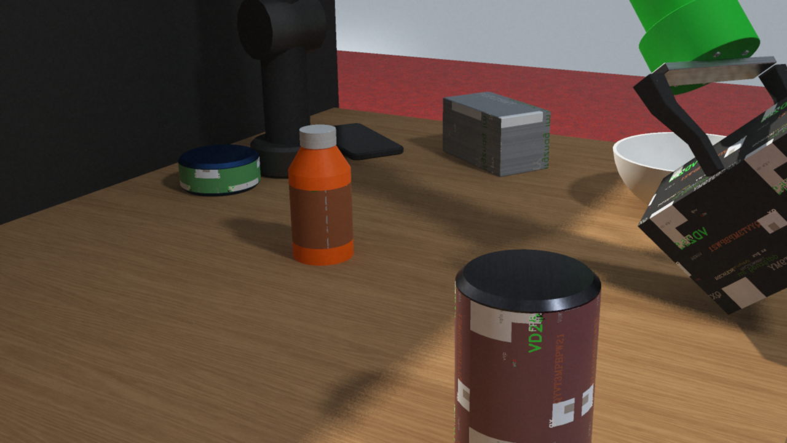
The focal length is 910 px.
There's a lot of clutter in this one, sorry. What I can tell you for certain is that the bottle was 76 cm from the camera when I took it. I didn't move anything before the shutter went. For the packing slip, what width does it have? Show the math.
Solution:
Depth = 76.0 cm (your figure)
Opposite edges: (290, 196), (351, 193)
Apparent span = sqrt((351 - 290)^2 + (196 - 193)^2) = 61 px
Physical span = depth * apparent span / focal length = 76.0 * 61 / 910 = 5.1 cm
